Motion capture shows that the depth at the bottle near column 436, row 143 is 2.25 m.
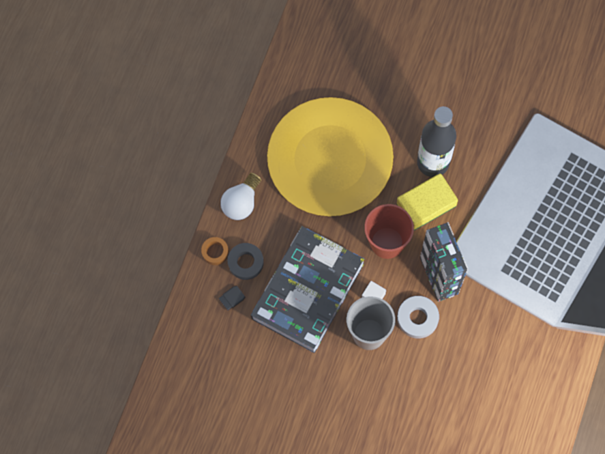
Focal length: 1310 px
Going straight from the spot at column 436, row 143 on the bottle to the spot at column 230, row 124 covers 0.96 m.
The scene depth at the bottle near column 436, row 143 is 2.25 m.
